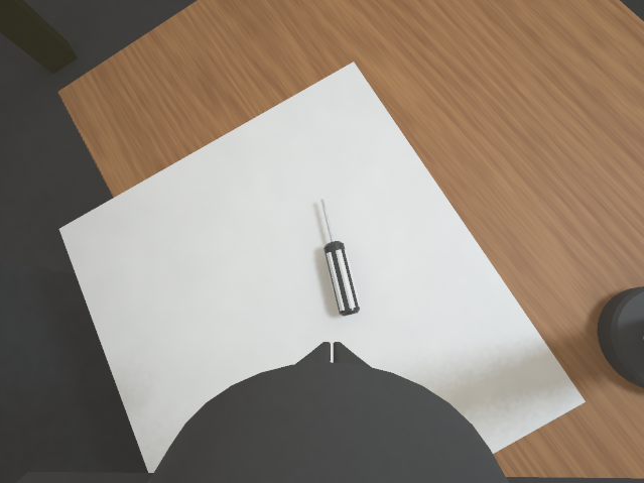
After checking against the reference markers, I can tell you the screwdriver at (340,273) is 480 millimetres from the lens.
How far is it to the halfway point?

240 millimetres

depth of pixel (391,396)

72 millimetres

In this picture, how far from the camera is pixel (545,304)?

473 millimetres

